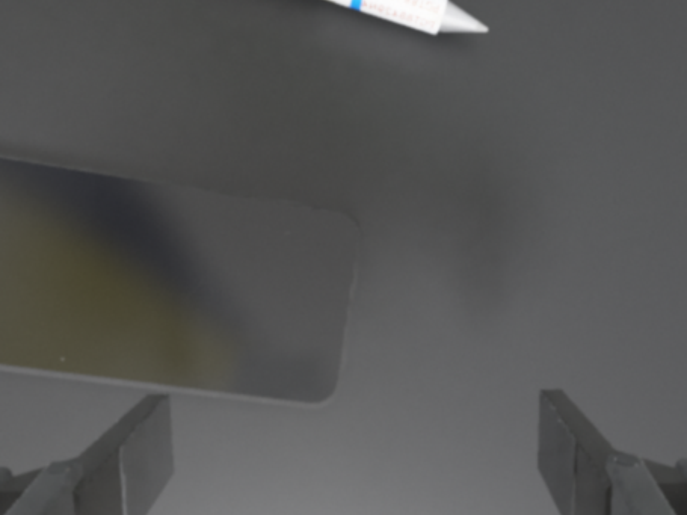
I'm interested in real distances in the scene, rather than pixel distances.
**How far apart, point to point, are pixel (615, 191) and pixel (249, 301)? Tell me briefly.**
5.9 inches or so.

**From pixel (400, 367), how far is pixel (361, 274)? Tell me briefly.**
About 1.4 inches apart.

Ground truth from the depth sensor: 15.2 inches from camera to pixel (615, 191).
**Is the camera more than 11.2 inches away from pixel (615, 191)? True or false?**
true

